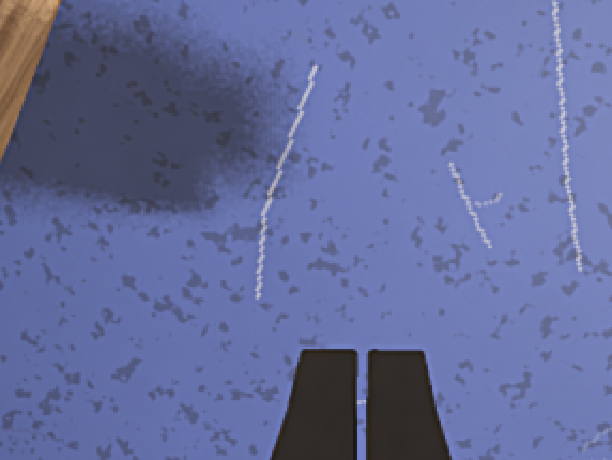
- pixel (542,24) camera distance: 139mm
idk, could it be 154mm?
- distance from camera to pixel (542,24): 139mm
